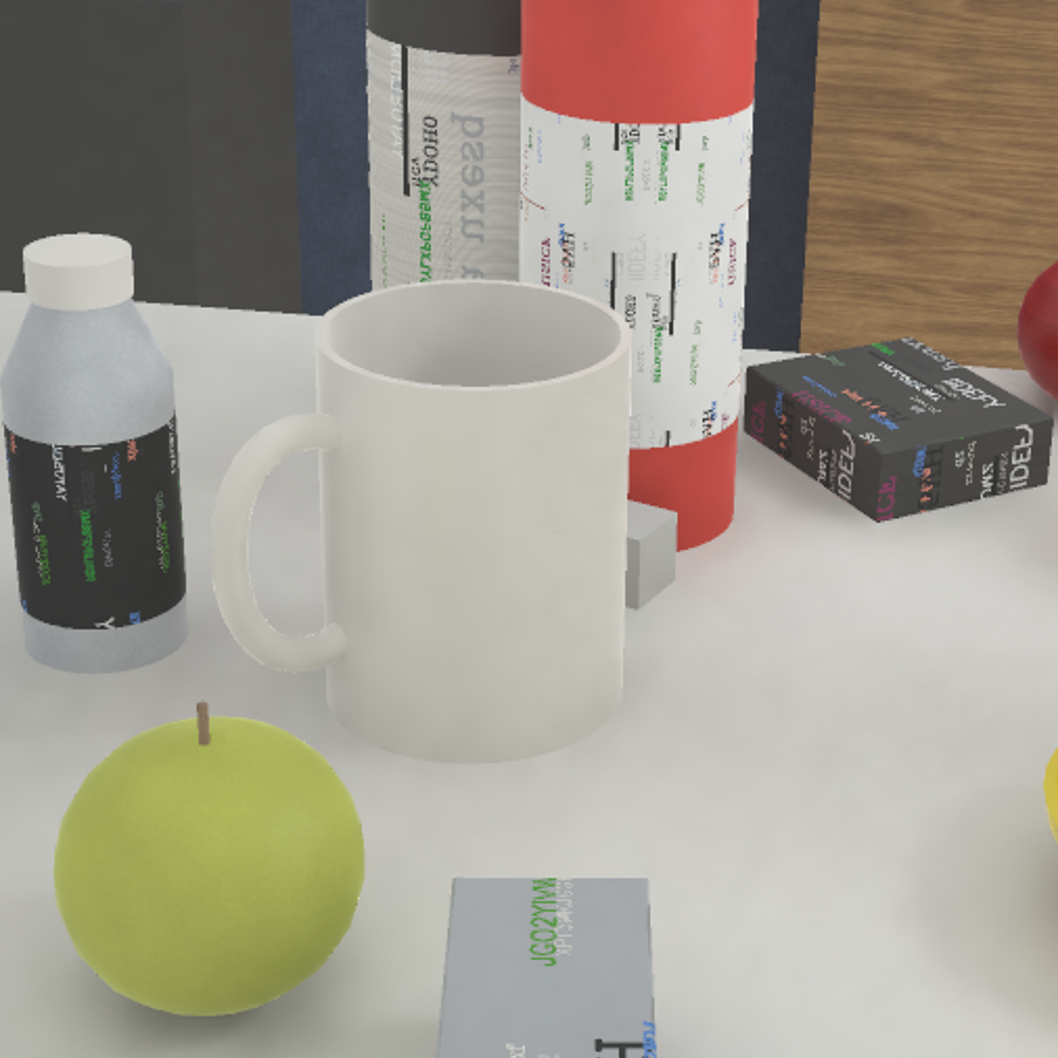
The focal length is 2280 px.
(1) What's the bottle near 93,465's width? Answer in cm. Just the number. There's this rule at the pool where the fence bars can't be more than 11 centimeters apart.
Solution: 5
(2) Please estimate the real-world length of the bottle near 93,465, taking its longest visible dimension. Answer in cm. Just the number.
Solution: 13
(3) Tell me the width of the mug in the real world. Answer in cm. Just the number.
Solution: 11
